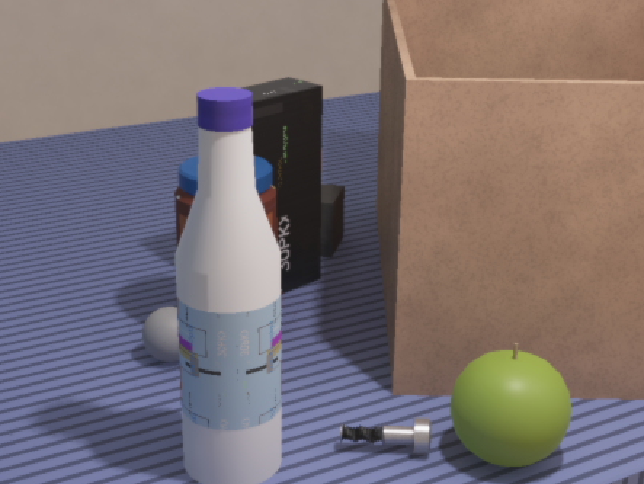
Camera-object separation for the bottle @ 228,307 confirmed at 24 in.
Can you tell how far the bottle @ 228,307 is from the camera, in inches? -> It's 24 in, as stated.
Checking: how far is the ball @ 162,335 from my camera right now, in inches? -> That's 30.6 in.
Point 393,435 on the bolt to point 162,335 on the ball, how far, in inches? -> I get 7.5 in.
